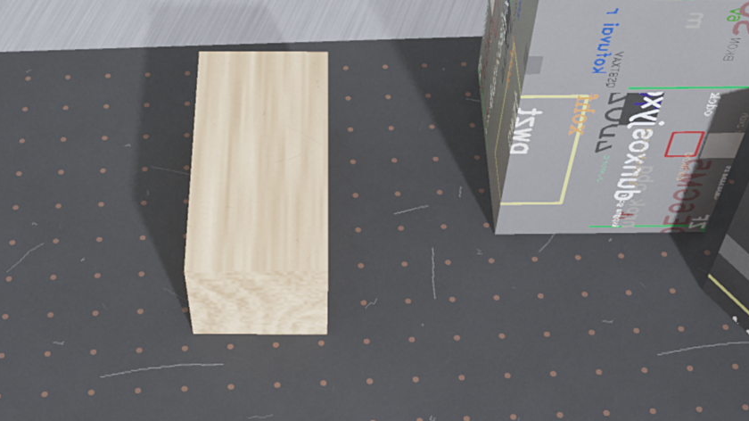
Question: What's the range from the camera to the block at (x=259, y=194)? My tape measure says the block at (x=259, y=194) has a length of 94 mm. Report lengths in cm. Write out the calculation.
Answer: Real size = 9.4 cm (given)
Edges: (256, 52), (256, 333)
Size in the image = 333 - 52 = 281 px
Focal length ~ 1380 px
Depth = focal length * real size / size in the image = 1380 * 9.4 / 281 = 46.2 cm
